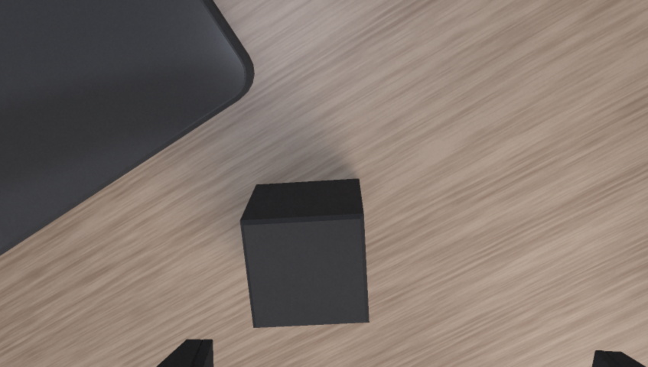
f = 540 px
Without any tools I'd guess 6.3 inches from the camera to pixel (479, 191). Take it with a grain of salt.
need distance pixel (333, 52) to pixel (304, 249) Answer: 2.4 inches
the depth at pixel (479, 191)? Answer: 7.1 inches
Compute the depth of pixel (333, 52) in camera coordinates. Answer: 6.6 inches
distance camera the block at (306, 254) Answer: 6 inches
